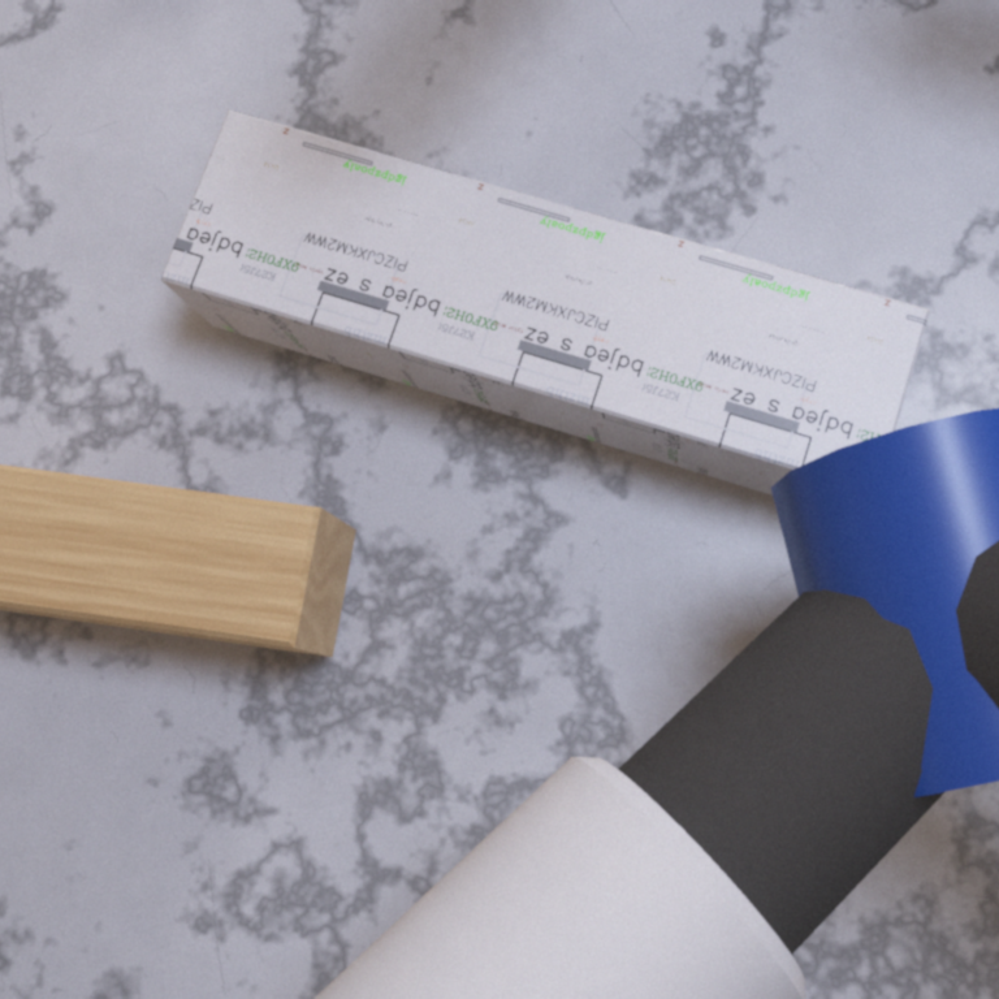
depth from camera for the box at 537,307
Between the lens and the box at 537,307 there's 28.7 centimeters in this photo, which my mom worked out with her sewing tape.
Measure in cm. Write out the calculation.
Depth = 28.7 cm (as stated)
No estimate is needed, so the answer is 28.7 cm.
